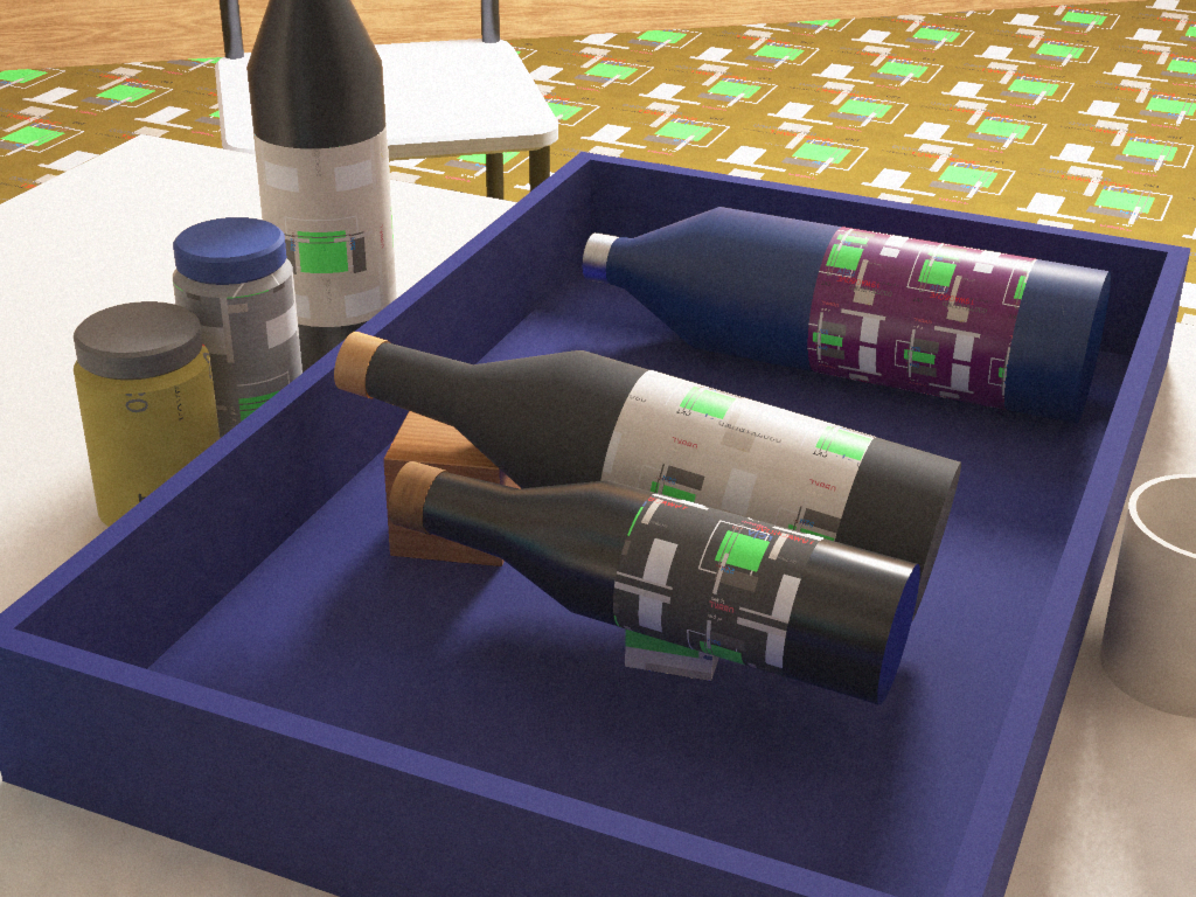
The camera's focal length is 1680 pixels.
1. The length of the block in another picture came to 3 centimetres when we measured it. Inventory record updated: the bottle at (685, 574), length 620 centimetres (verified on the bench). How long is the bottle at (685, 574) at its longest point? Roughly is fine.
It looks closer to 23 centimetres, so I'd double-check that 620 centimetres.
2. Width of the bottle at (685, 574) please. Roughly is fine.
Looks like 6 centimetres.
